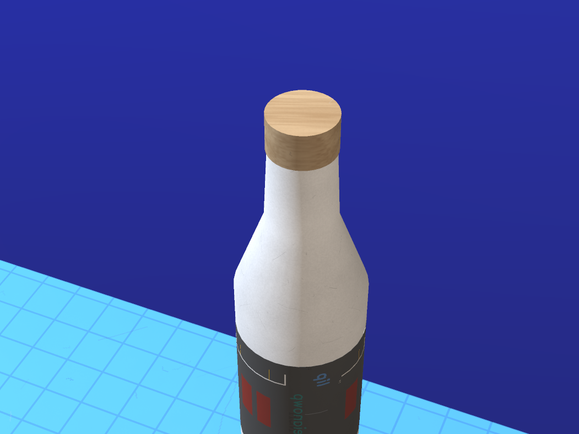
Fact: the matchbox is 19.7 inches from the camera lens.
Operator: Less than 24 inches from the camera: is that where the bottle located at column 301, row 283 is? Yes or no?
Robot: yes
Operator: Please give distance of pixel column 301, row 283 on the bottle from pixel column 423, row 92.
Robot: around 19.1 inches
